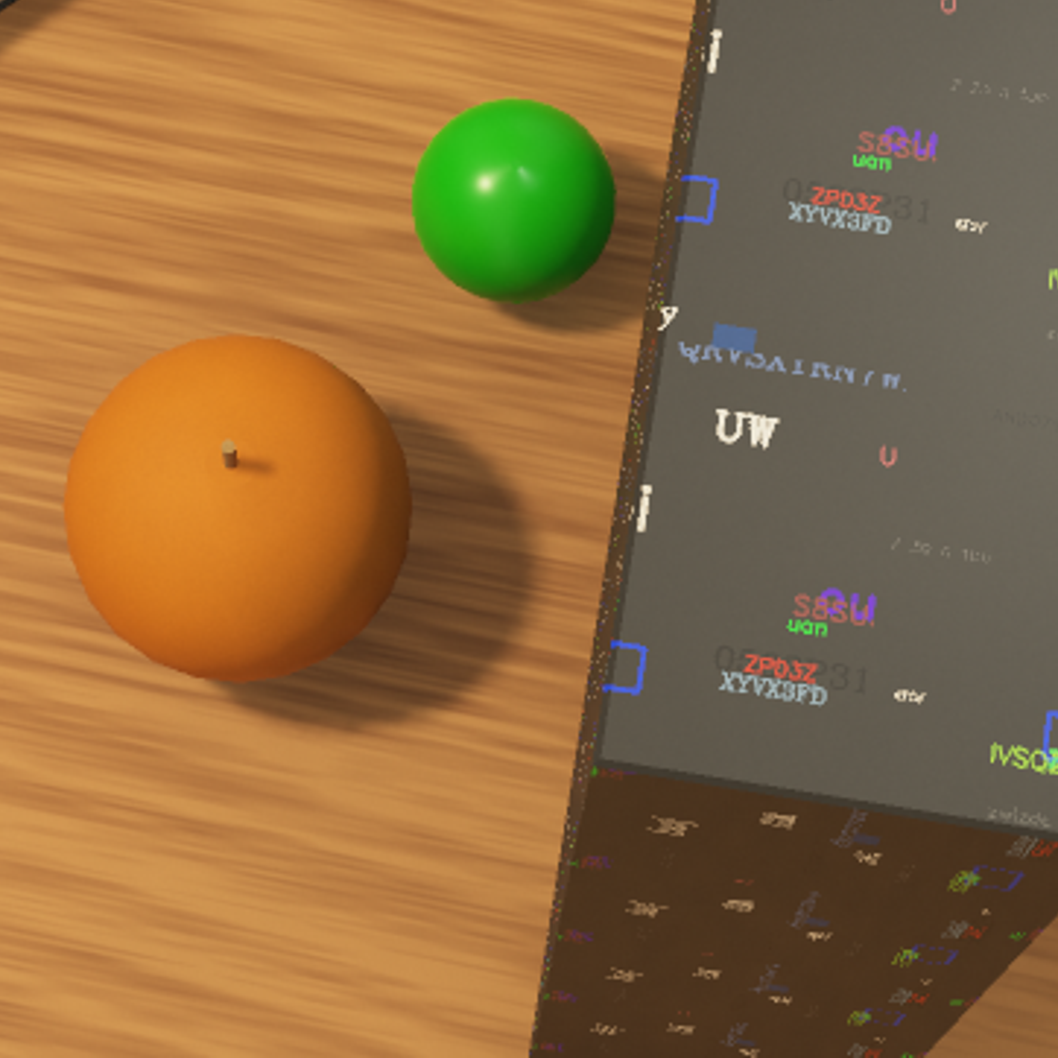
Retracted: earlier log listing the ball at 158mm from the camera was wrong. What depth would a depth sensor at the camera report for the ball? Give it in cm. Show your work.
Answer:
Physical span ~ 3.9 cm
Edge pixels: (442, 272), (584, 129)
Span in pixels = sqrt((584 - 442)**2 + (272 - 129)**2) = 202 px
Focal length ~ 3780 px
Distance from the camera = focal length * physical span / span in pixels = 3780 * 3.9 / 202 = 73.0 cm
